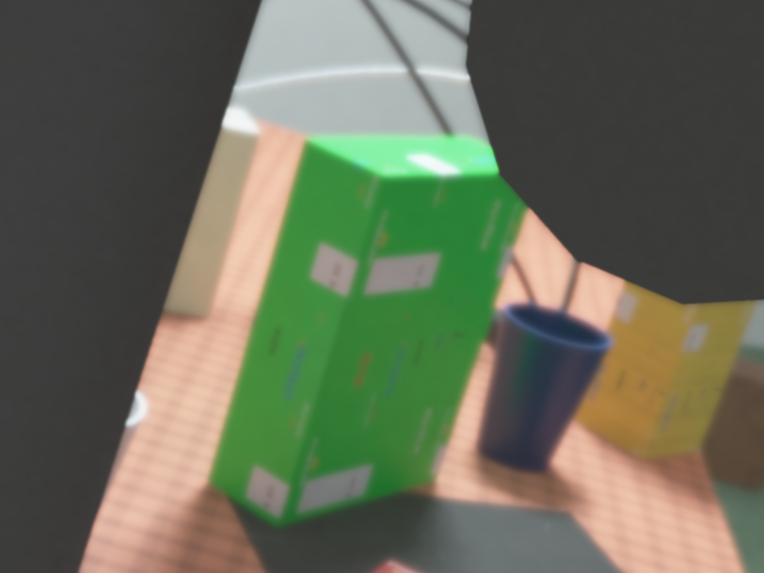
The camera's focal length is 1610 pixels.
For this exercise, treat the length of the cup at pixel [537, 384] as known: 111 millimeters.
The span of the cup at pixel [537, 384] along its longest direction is 111 millimeters.
